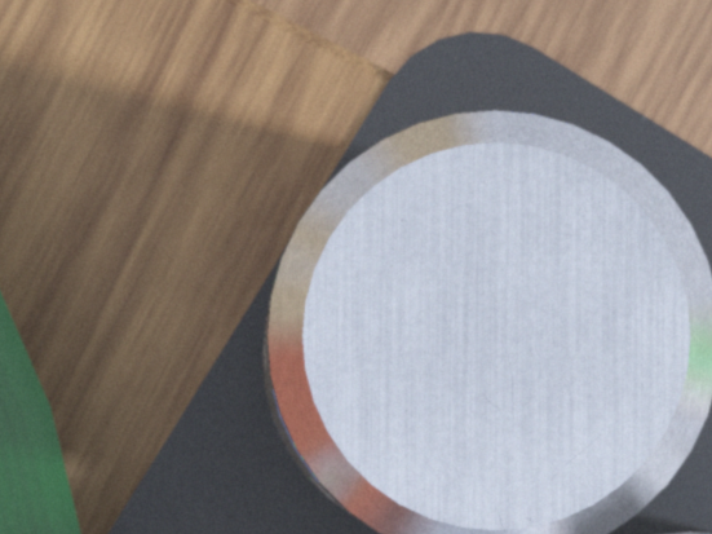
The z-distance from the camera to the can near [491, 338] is 19.2 inches.
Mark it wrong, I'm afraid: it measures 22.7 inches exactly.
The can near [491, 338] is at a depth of 22.7 inches.
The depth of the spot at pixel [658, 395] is 22.7 inches.
